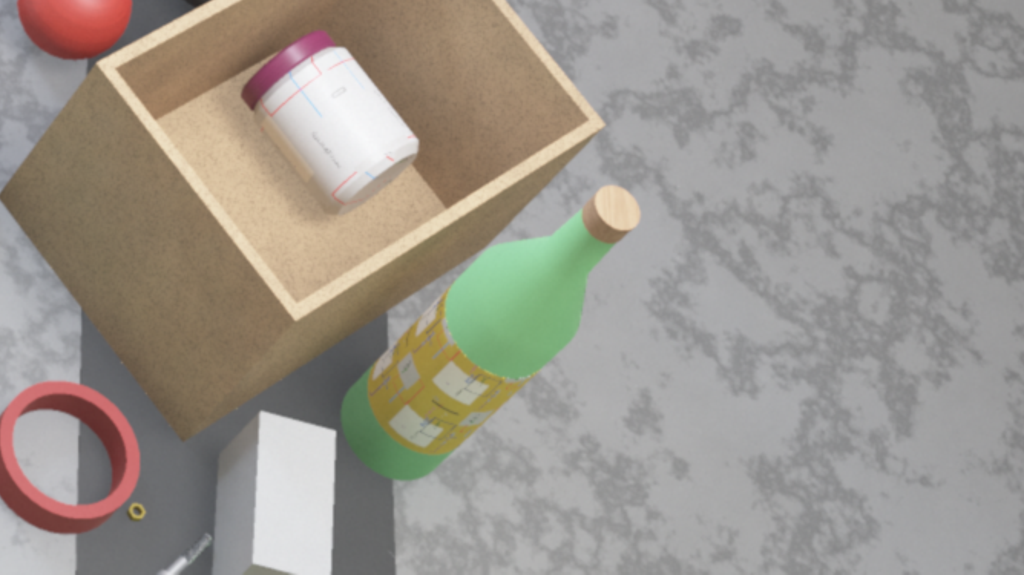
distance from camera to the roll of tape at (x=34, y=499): 218cm.
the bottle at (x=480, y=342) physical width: 7cm.
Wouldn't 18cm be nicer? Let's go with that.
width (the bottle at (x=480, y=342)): 7cm.
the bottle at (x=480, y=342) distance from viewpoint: 220cm.
